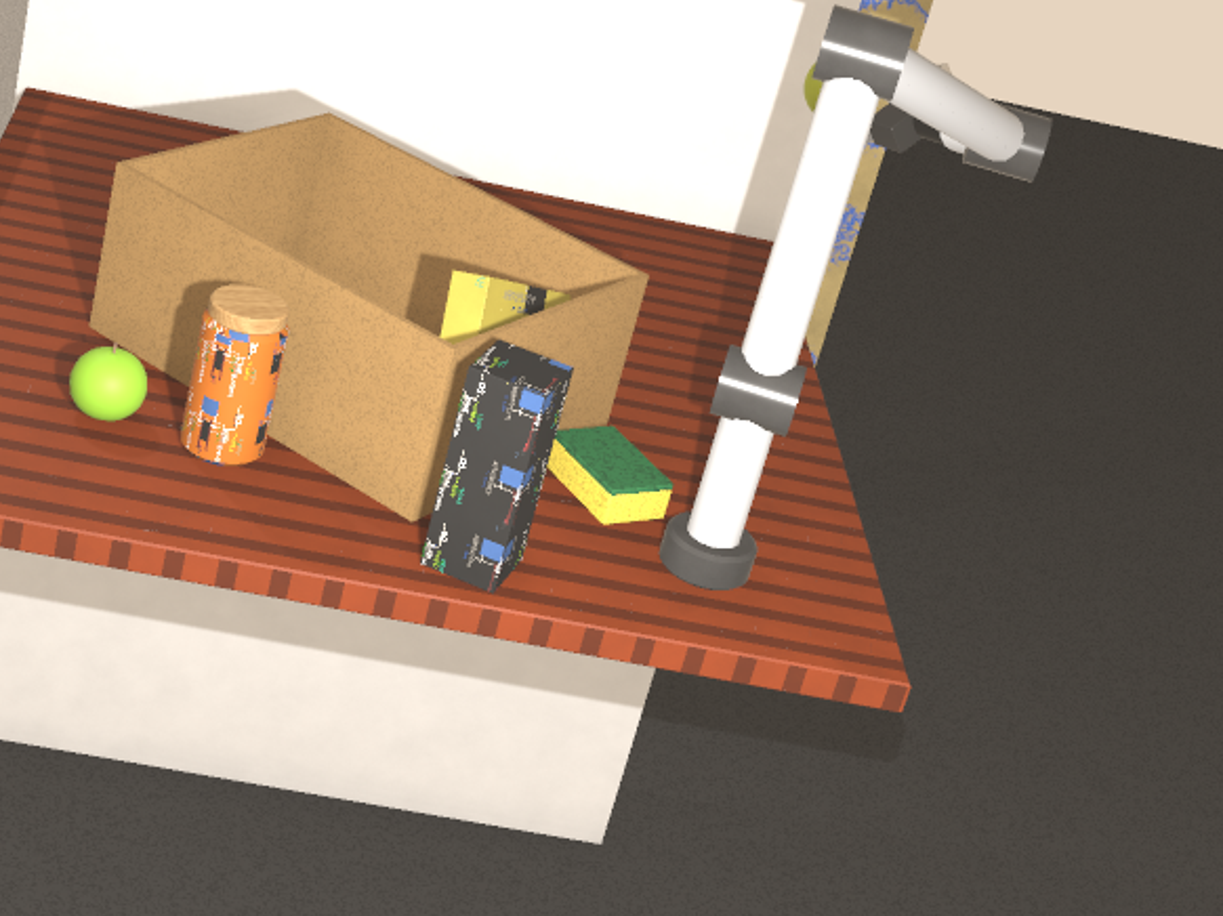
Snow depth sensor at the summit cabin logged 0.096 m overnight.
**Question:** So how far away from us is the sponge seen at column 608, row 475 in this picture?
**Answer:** 2.08 m

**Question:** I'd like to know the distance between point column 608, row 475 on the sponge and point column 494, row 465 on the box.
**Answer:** 0.22 m

